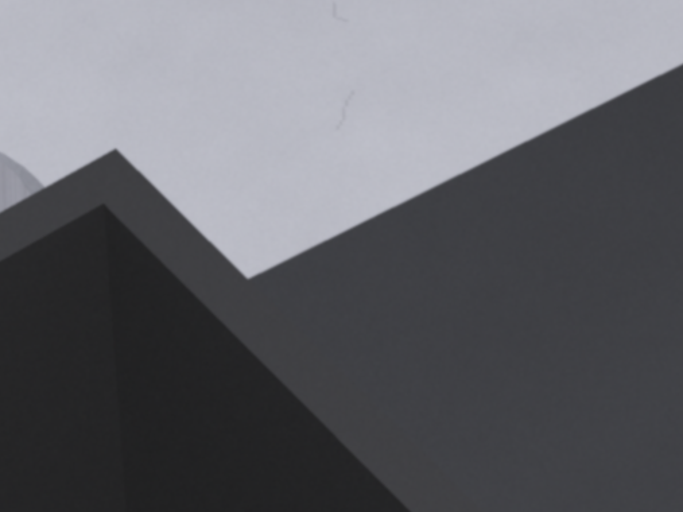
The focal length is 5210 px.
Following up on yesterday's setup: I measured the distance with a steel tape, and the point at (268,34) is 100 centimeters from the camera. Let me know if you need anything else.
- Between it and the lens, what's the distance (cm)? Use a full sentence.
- The depth of the point at (268,34) is 100 centimetres.
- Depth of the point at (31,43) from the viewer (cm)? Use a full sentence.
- The point at (31,43) is at a depth of 99.9 centimetres.
